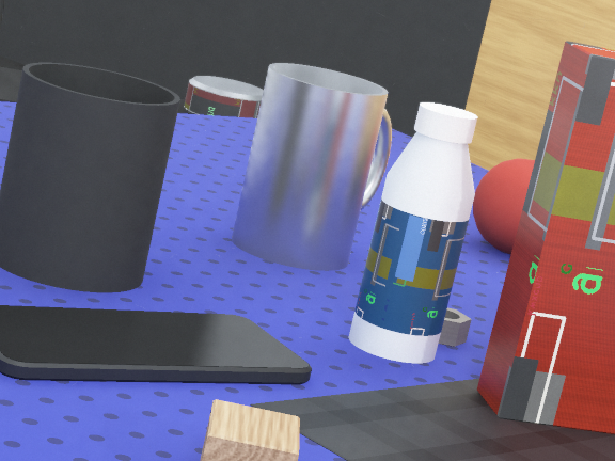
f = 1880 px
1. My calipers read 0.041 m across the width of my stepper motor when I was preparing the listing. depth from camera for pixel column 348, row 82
Approximately 1.132 m.
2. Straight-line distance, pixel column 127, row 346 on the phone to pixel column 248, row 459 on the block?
Estimated: 0.157 m.
